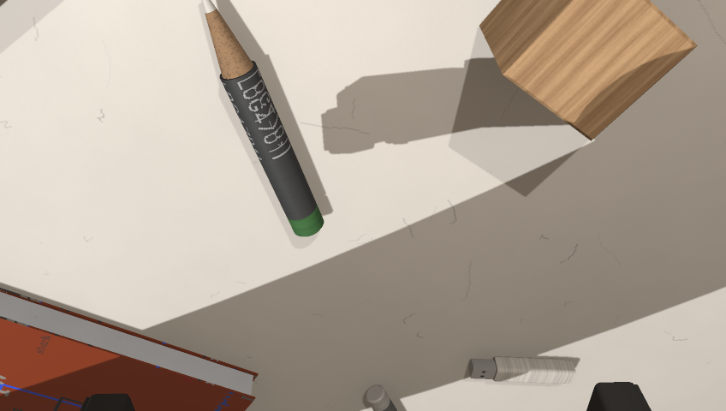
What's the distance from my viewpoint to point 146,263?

Its depth is about 26.3 cm.

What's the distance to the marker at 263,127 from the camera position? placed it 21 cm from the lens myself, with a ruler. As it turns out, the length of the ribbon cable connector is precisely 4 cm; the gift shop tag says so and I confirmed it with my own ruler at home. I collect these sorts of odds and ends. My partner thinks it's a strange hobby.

The camera is 21 cm from the marker at 263,127.

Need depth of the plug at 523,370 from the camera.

Depth: 30.8 cm.

